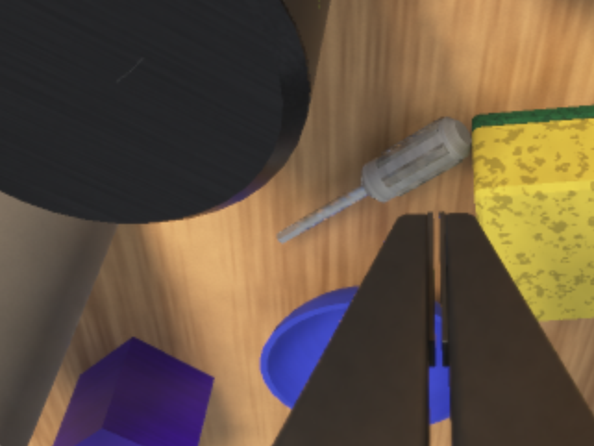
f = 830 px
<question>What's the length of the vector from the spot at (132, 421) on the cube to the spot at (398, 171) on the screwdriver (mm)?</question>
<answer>They're about 169 mm apart.</answer>
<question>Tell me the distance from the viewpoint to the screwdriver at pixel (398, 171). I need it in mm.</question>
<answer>Close to 278 mm.</answer>
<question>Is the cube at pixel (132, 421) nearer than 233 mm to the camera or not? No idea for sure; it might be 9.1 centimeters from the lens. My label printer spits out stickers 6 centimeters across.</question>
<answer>No</answer>
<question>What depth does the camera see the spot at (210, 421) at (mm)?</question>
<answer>It's about 438 mm away.</answer>
